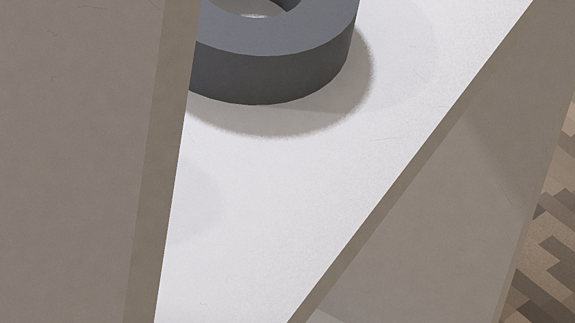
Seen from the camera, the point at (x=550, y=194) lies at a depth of 101 centimeters.
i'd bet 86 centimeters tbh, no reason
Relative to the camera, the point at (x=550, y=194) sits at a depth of 101 centimeters.
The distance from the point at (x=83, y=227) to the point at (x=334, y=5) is 21 centimeters.
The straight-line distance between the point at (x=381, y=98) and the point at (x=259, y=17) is 5 centimeters.
